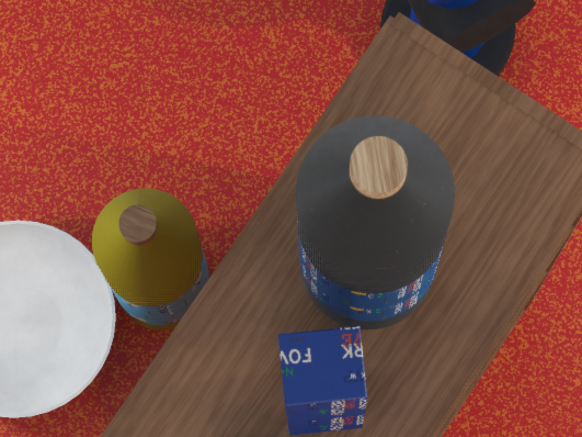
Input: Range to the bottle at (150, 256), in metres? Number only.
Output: 1.92
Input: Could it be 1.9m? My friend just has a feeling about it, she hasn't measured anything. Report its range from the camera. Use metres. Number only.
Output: 1.92
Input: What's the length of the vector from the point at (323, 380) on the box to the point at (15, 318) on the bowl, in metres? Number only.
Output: 0.89
